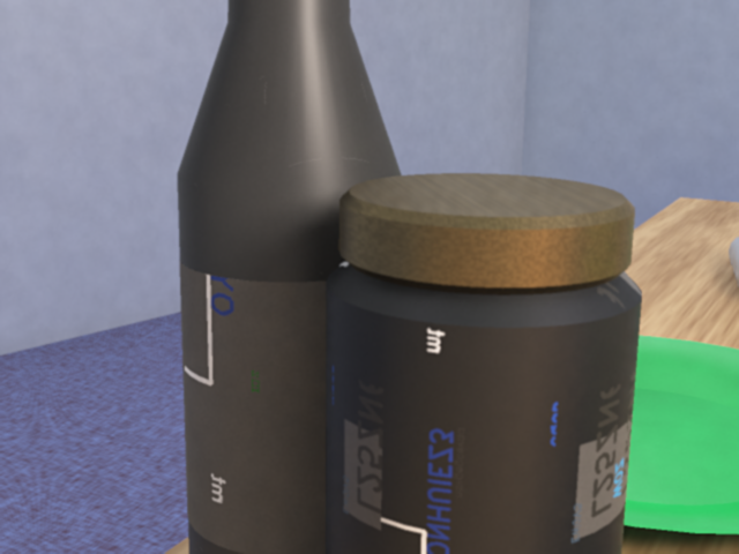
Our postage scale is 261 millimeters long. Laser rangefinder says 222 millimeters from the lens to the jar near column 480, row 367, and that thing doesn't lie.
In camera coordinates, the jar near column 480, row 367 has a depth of 222 millimeters.
